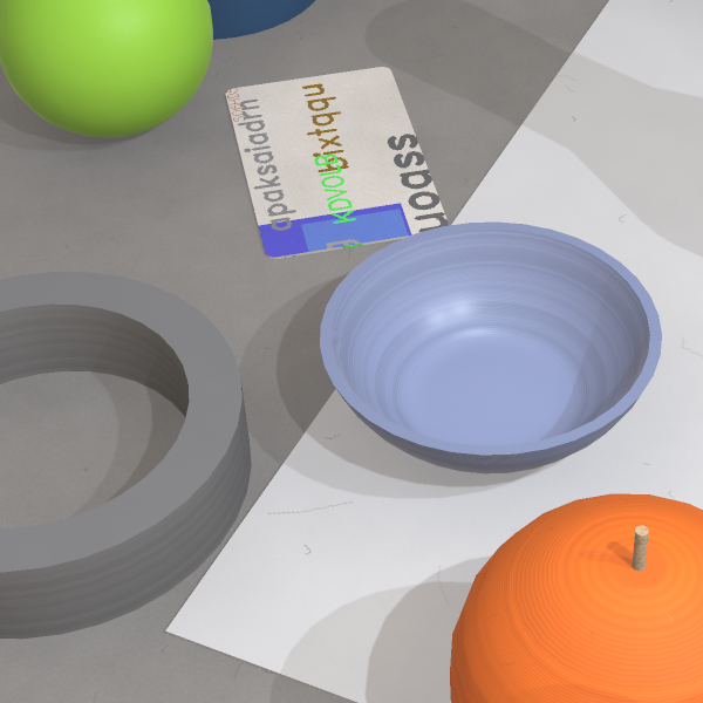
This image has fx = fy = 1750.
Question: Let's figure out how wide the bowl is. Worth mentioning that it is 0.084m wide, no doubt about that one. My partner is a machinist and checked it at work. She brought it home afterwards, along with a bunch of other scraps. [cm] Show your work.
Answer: True size = 8.4 cm (as stated)
So the width is 8.4 cm.
